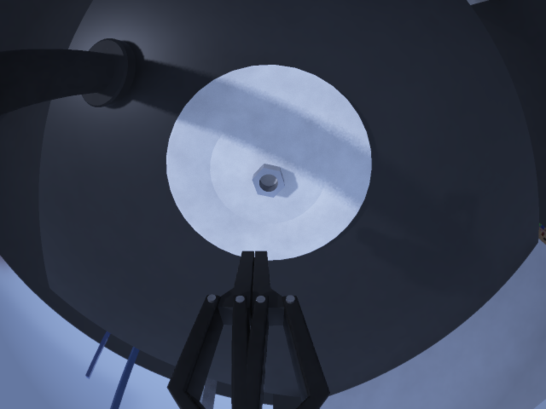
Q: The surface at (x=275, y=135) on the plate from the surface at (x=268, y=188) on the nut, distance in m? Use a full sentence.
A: Between the surface at (x=275, y=135) on the plate and the surface at (x=268, y=188) on the nut, the distance is 0.062m.
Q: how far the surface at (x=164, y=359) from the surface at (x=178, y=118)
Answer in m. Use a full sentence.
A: A straight line from the surface at (x=164, y=359) to the surface at (x=178, y=118) would be 0.719m long.
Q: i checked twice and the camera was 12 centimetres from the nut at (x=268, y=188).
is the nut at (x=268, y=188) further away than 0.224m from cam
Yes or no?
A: No.
